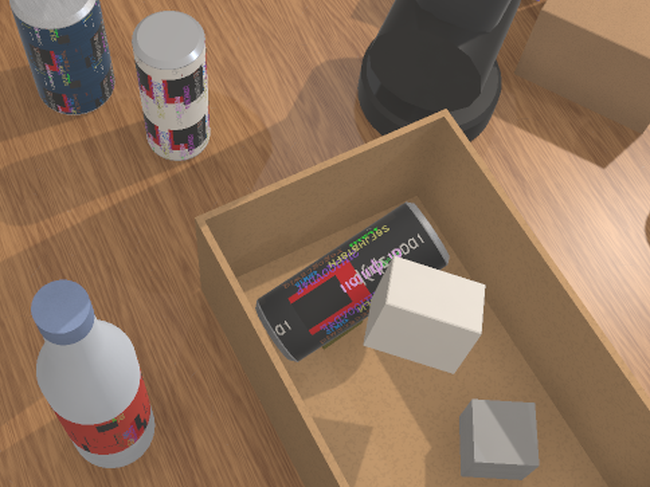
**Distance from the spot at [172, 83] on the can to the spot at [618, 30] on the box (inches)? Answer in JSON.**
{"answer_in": 14.2}

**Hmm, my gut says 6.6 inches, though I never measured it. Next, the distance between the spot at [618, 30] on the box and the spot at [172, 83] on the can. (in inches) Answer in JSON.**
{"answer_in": 14.2}

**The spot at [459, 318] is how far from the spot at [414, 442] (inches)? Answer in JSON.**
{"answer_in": 5.6}

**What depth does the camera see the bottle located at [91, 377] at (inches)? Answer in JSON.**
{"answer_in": 21.1}

